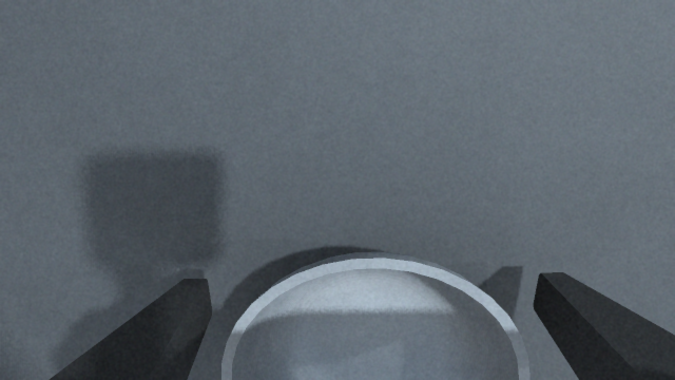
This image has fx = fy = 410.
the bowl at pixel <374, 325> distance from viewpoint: 13.5 cm.
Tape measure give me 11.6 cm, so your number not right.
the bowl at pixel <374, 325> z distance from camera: 11.6 cm.
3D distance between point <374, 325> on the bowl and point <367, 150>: 5.1 cm.
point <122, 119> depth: 10 cm.
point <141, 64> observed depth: 9.5 cm.
